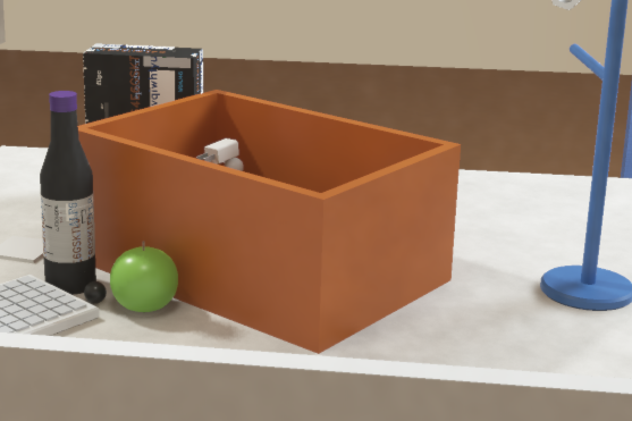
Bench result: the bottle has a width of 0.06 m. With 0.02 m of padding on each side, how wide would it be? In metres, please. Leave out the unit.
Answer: 0.1
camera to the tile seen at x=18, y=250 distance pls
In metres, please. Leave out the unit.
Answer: 1.55
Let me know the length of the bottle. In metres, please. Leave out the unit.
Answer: 0.25
